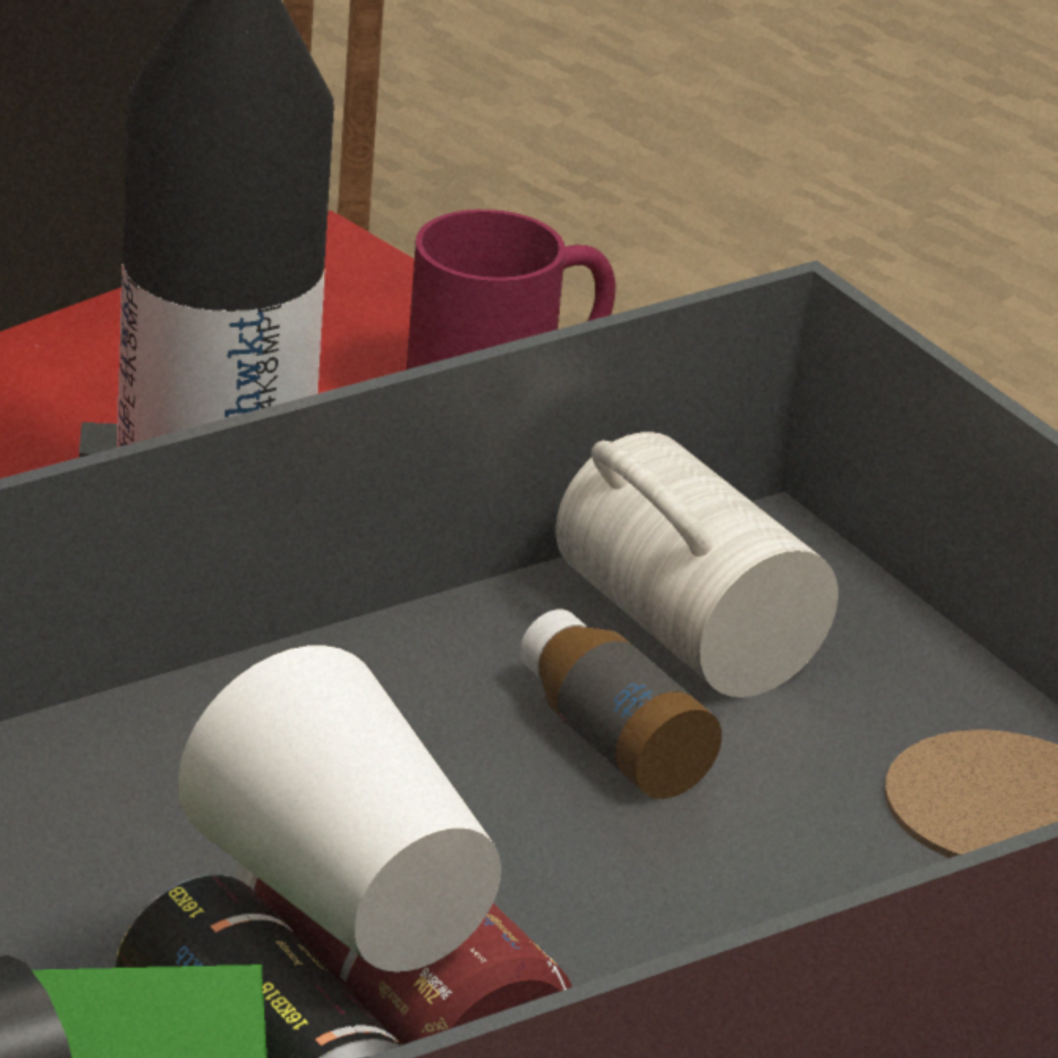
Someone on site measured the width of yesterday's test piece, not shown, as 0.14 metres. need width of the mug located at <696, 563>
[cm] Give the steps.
Distance from the camera ≈ 188.3 cm
Edge pixels: (642, 627), (745, 497)
Size in the image = √((745 − 642)² + (627 − 497)²) = 166 px
Focal length ≈ 4350 px
True size = distance from the camera × size in the image / focal length = 188.3 × 166 / 4350 = 7.2 cm
